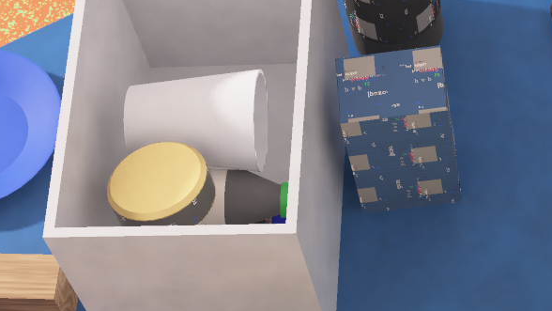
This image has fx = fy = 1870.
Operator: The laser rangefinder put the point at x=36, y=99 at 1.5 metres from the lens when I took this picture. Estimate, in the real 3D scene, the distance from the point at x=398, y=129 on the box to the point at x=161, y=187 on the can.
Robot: ~0.17 metres
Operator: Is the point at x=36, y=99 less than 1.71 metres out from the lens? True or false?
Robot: true
